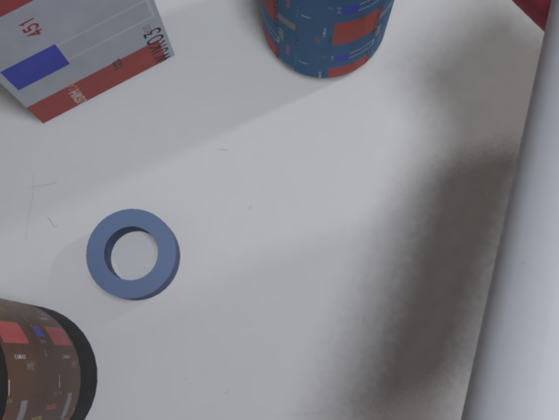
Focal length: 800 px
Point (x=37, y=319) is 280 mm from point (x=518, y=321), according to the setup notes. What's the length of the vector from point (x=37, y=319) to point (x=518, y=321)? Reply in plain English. Point (x=37, y=319) and point (x=518, y=321) are 280 mm apart.
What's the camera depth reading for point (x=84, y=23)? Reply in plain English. The camera sees point (x=84, y=23) at a depth of 422 mm.
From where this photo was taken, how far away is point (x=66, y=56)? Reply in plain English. Point (x=66, y=56) sits 446 mm from the camera.
